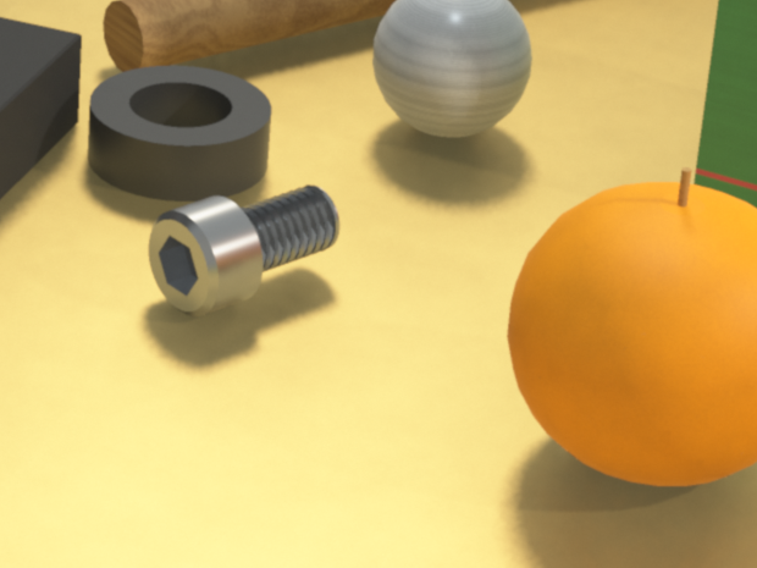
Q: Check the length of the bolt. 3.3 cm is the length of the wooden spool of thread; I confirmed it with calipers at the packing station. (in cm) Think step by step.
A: Distance ≈ 91.0 cm
Endpoints: (152, 274), (338, 212)
Size in the image = √((338 - 152)² + (274 - 212)²) = 196 px
Focal length ≈ 3180 px
True size = distance · size in the image / focal length = 91.0 · 196 / 3180 = 5.6 cm
